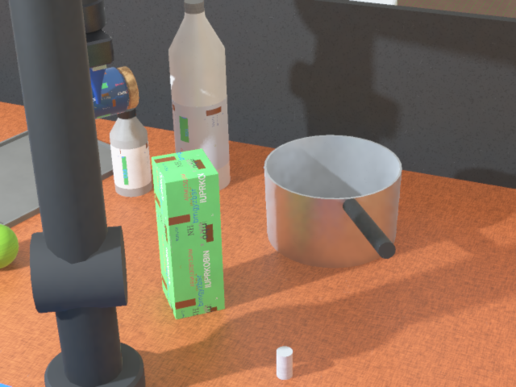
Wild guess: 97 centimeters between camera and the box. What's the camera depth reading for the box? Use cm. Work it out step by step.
Actual span ~ 22.0 cm
Edge pixels: (183, 151), (197, 315)
Span in the image = sqrt((197 - 183)**2 + (315 - 151)**2) = 165 px
Focal length ~ 940 px
Depth = focal length * actual span / span in the image = 940 * 22.0 / 165 = 125.3 cm
